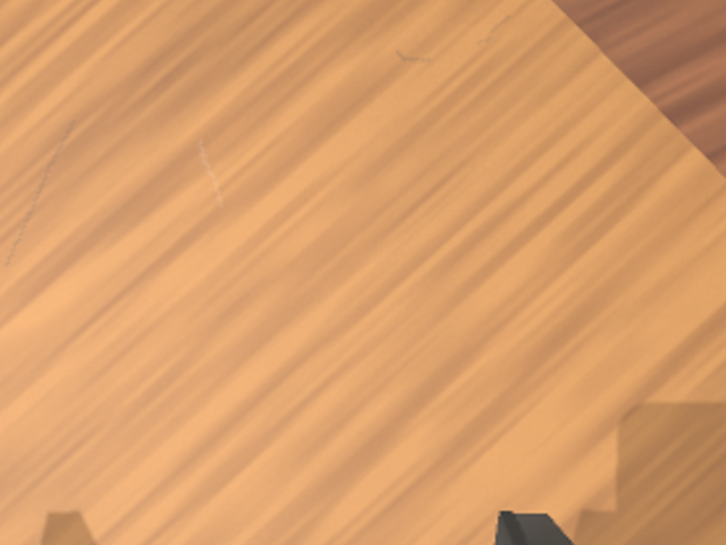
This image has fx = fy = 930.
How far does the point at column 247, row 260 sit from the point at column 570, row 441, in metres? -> approximately 0.075 m
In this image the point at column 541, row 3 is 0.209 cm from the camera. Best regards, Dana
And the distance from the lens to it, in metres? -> About 0.209 m, going by the photo. Is 0.209 cm a typo?
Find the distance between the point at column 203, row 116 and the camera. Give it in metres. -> approximately 0.199 m
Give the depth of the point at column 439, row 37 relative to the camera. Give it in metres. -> approximately 0.206 m
